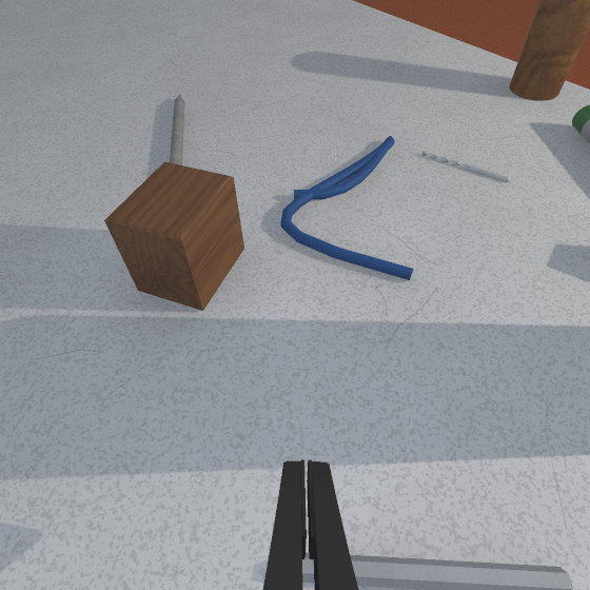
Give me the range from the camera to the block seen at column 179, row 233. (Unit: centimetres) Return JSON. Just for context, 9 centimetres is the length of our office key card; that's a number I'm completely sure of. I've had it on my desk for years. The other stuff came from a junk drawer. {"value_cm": 17}
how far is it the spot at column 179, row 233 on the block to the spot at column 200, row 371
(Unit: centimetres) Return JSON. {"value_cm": 6}
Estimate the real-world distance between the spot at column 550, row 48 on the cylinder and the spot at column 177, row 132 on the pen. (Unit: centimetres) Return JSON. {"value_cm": 28}
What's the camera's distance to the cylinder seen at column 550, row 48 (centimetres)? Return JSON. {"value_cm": 31}
